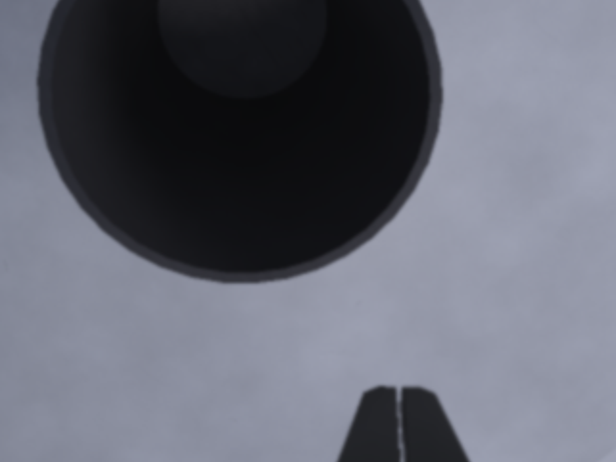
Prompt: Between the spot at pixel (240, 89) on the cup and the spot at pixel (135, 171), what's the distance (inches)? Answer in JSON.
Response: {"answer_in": 3.4}

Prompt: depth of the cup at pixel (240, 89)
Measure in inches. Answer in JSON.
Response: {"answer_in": 11.8}

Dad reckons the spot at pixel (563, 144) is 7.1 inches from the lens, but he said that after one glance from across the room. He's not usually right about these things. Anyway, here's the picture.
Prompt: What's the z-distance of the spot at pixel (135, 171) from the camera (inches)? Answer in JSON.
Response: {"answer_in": 8.8}

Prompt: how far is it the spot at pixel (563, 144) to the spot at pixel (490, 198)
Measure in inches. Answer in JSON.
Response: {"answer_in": 1.4}

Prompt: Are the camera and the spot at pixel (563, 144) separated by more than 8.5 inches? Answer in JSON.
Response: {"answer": true}

